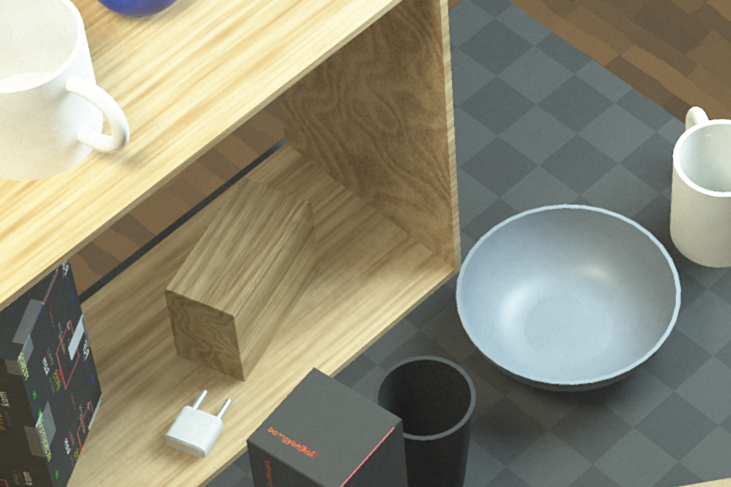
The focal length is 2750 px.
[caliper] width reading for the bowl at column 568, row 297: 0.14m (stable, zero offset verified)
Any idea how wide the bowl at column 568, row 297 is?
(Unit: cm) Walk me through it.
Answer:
Actual span ≈ 14.0 cm (from the question)
So the width is 14.0 cm.
